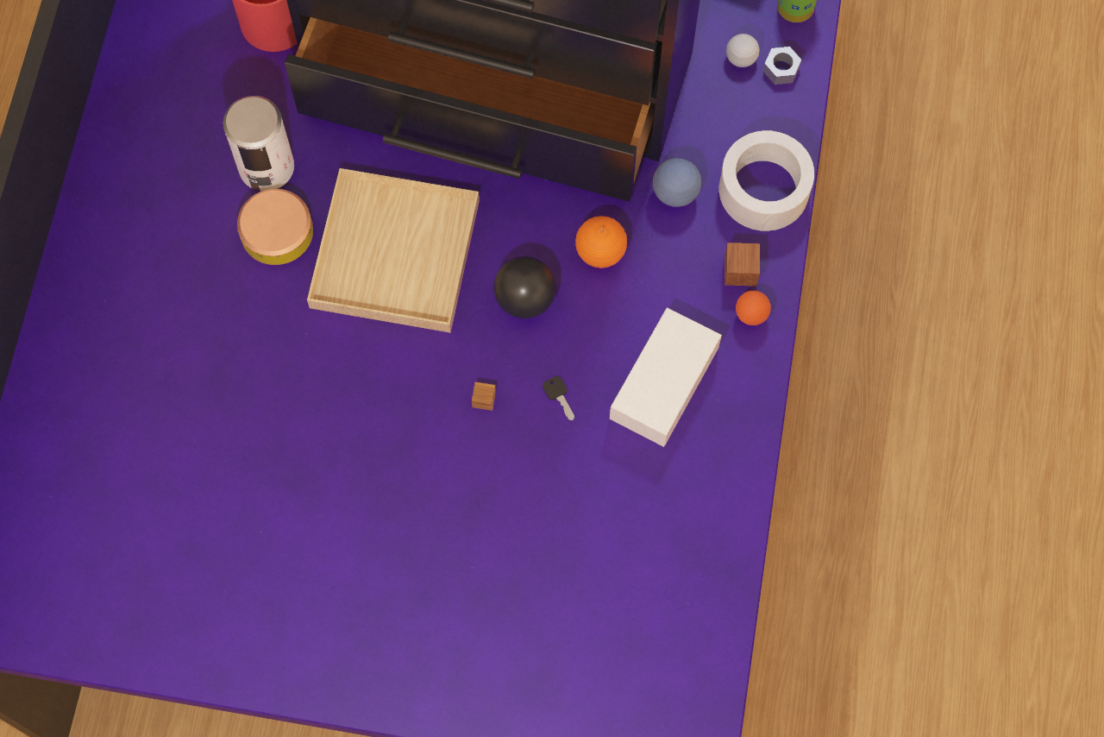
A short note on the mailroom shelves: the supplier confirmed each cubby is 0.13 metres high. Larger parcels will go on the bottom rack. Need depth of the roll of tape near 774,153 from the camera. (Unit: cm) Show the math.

Real span ≈ 10.4 cm
Opposite edges: (722, 172), (810, 189)
Span in the image = sqrt((810 - 722)^2 + (189 - 172)^2) = 90 px
Focal length ≈ 1880 px
Depth = focal length * real span / span in the image = 1880 * 10.4 / 90 = 217.2 cm
